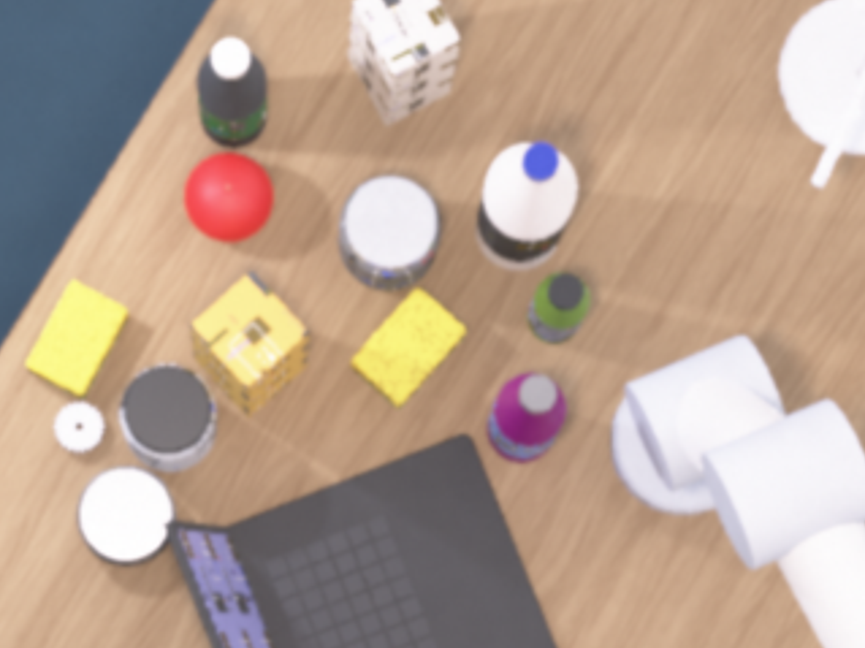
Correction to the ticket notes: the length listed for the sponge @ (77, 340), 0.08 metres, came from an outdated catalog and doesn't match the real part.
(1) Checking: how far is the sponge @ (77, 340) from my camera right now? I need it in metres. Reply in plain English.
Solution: It's 3.38 metres away.
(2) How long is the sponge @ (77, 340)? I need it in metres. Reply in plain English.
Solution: Maybe 0.09 metres.
